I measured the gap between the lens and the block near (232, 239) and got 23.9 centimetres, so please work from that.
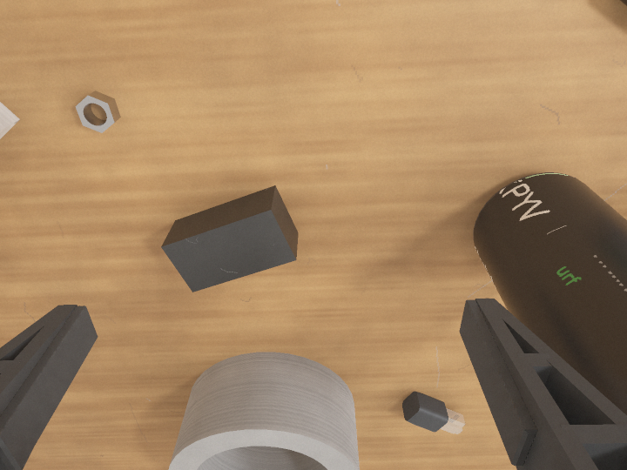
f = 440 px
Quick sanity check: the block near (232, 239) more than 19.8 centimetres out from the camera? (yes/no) yes
